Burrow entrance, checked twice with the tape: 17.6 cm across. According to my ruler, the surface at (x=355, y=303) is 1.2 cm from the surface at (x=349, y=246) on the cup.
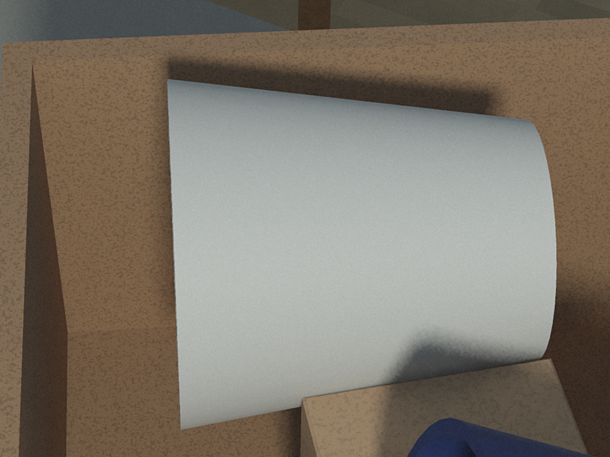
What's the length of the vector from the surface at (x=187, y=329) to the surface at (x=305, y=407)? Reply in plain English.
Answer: Straight line: 3.6 cm.
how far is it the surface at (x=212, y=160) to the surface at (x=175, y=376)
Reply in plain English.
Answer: Straight line: 13.8 cm.
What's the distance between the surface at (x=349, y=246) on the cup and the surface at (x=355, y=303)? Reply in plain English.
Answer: 1.2 cm
